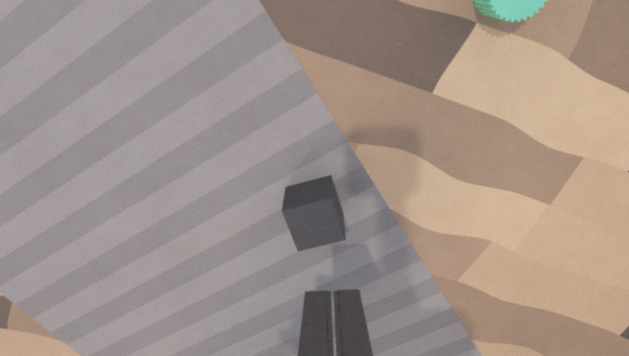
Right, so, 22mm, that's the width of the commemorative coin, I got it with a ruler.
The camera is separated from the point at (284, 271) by 248mm.
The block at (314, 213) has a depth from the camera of 198mm.
